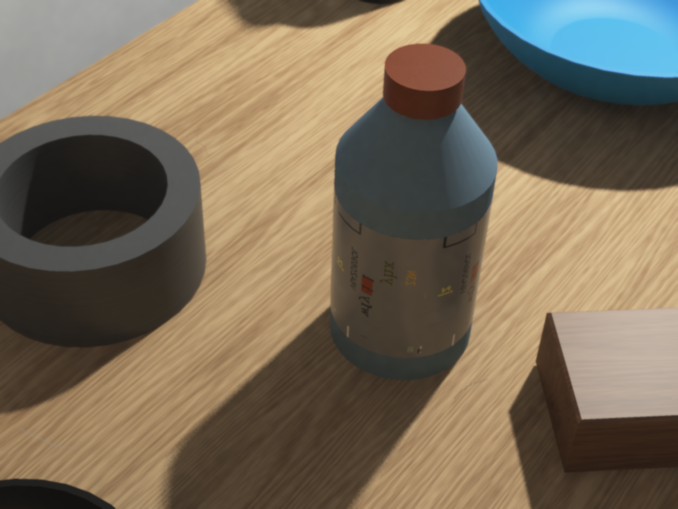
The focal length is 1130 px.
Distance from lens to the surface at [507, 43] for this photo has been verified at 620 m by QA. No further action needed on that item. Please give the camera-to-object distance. Roughly 616 mm. The 620 m figure must have the wrong number or unit.
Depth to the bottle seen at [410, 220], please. About 425 mm
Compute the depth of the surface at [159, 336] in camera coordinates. About 505 mm
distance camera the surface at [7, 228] About 483 mm
